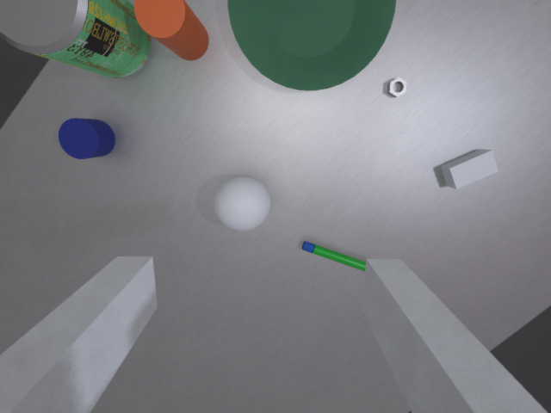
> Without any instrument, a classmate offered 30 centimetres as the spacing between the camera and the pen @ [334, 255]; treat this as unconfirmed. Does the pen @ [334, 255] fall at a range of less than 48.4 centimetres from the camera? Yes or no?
yes
